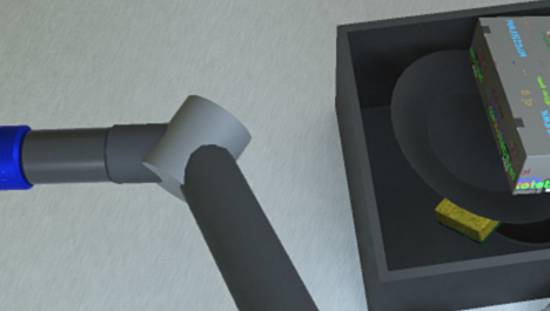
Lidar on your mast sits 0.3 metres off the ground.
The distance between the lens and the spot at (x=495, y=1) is 1.244 metres.
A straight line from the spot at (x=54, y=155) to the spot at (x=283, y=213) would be 0.448 metres long.
